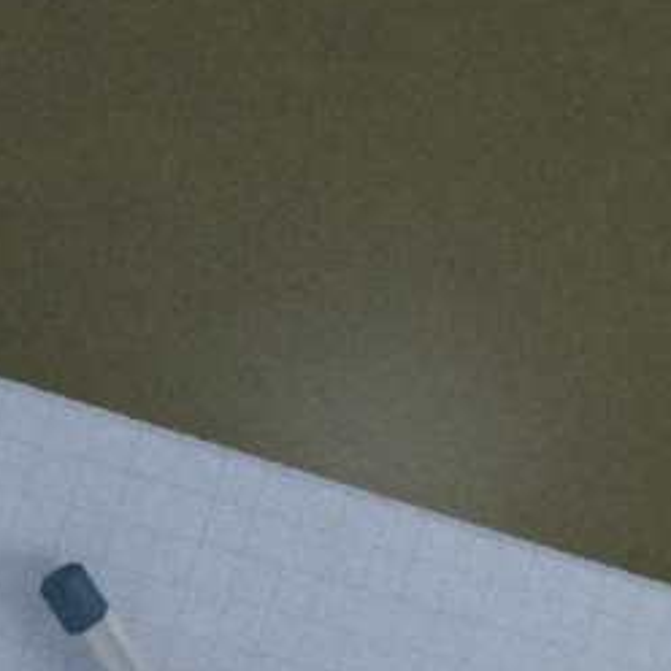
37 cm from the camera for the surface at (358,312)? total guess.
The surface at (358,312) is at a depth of 104 cm.
